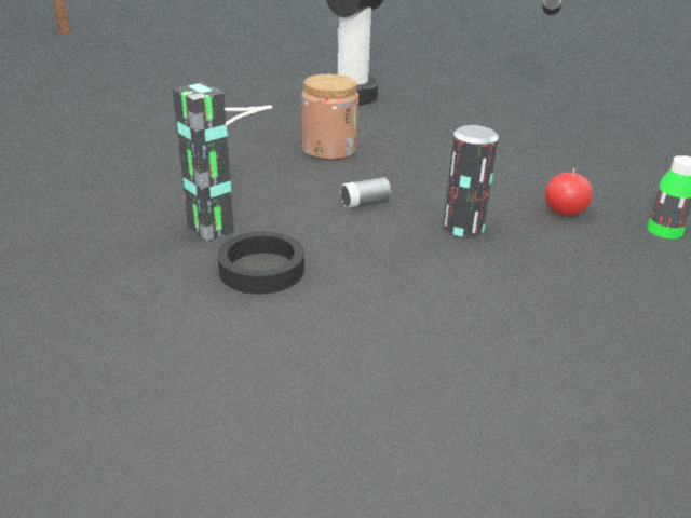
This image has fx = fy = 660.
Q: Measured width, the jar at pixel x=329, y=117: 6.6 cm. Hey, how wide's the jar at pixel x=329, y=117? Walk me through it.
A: Physical size = 6.6 cm, as given
No estimate is needed, so the answer is 6.6 cm.
